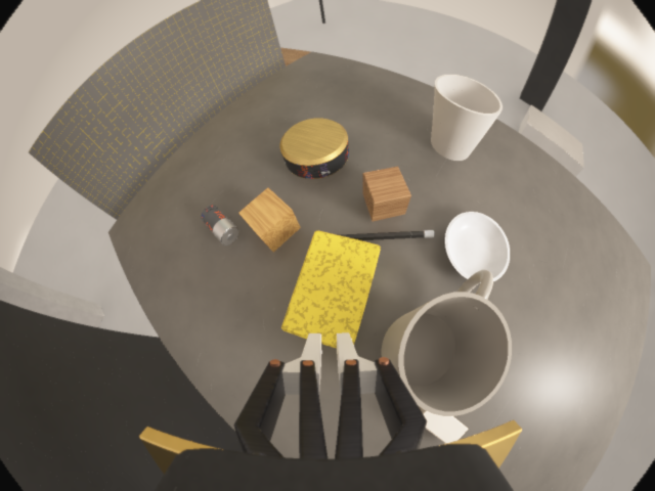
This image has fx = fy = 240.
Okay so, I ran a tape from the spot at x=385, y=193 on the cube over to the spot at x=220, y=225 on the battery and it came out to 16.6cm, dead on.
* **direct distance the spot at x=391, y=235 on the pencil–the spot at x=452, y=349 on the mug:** 12.2cm.
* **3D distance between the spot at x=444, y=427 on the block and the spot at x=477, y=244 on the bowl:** 17.5cm.
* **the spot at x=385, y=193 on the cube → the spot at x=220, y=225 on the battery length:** 16.6cm.
